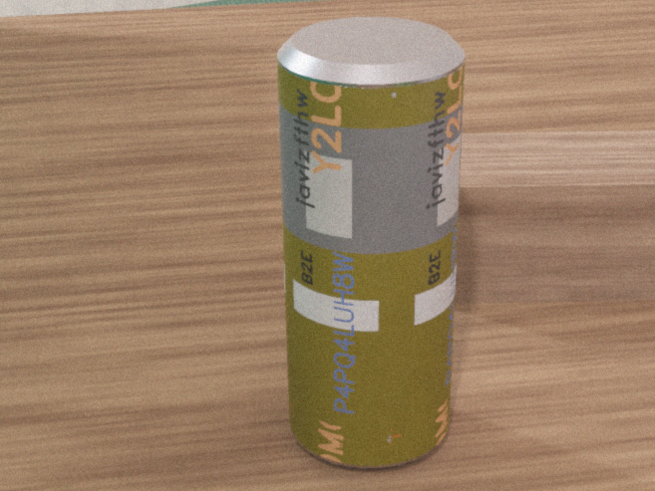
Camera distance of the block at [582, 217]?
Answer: 0.46 m
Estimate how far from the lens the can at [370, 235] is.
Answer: 0.34 m
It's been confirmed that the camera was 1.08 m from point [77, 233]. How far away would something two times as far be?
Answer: 2.16 m
